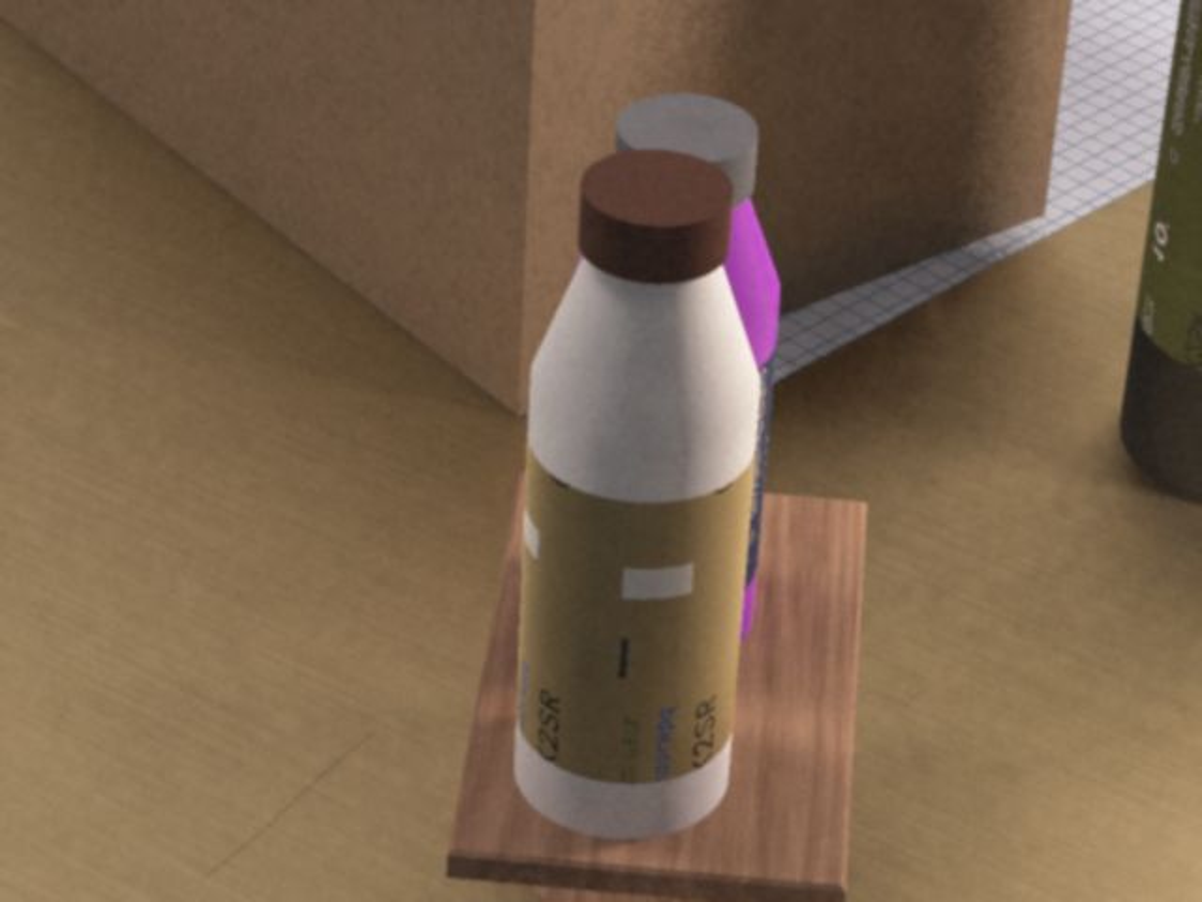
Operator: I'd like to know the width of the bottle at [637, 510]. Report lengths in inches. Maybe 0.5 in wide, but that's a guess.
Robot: 1.8
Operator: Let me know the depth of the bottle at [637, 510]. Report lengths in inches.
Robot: 29.6
